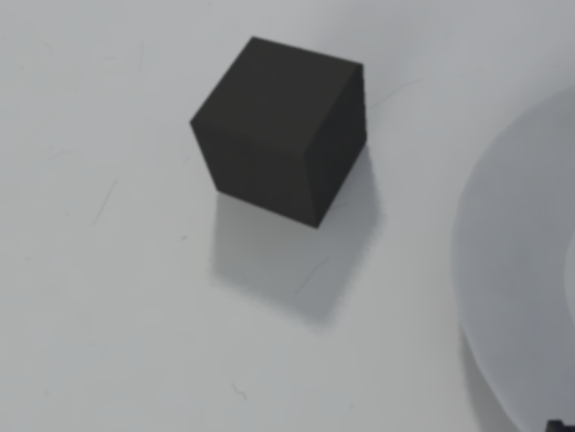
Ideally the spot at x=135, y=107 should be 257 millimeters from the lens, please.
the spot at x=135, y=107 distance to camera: 333 millimeters.
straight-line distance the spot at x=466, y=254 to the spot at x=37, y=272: 186 millimeters.
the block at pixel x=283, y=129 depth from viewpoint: 242 millimeters.
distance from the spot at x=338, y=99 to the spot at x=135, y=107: 133 millimeters.
